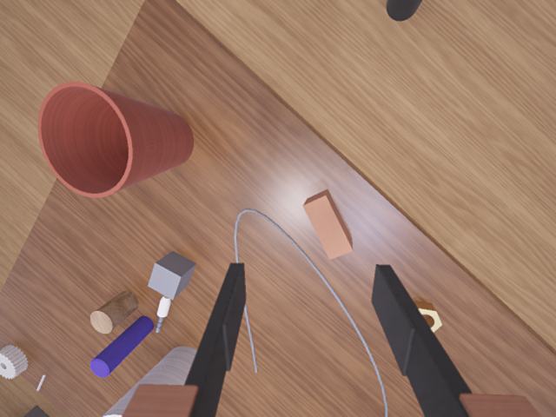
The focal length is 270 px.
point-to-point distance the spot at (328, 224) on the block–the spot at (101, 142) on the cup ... 0.212 meters.
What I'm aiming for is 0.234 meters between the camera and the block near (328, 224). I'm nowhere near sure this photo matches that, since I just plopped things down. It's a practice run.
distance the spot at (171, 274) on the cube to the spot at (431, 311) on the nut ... 0.258 meters.
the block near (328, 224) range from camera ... 0.239 meters.
